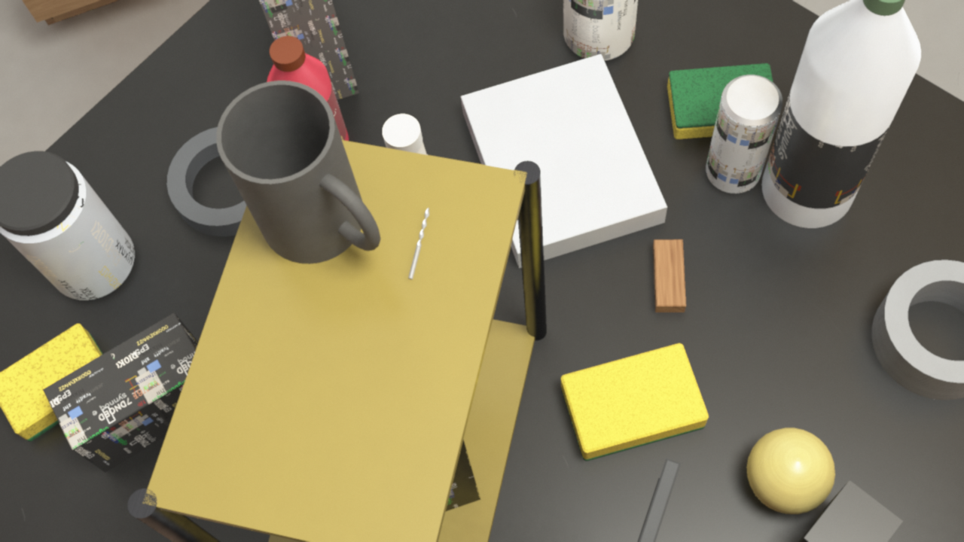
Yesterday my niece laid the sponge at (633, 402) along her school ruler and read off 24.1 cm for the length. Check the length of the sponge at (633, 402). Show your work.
Actual size = 24.1 cm (given)
There's nothing to calculate: the length is 24.1 cm.
